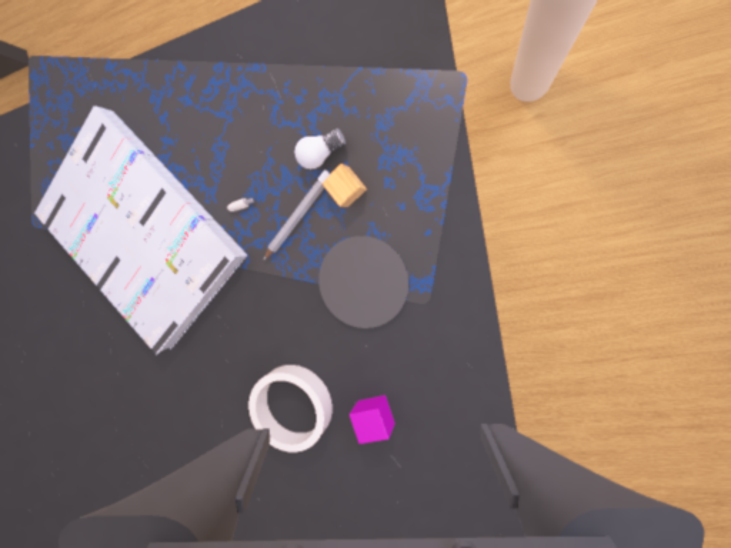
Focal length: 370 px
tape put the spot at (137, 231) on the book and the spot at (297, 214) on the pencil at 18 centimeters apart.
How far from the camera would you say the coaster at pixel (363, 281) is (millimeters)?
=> Approx. 347 millimetres.
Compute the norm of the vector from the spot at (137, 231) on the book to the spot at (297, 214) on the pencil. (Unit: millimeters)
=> 180 millimetres.
